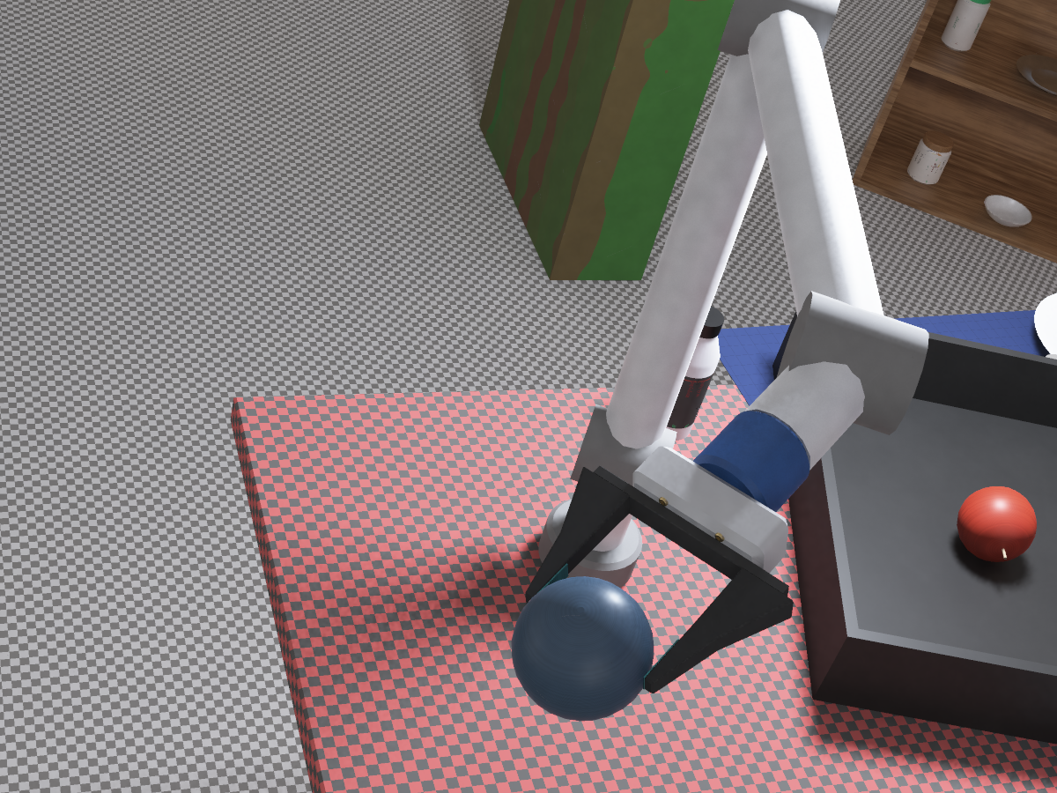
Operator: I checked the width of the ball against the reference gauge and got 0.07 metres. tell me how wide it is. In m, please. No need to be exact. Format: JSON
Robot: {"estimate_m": 0.07}
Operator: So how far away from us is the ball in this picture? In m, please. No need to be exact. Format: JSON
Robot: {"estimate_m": 0.77}
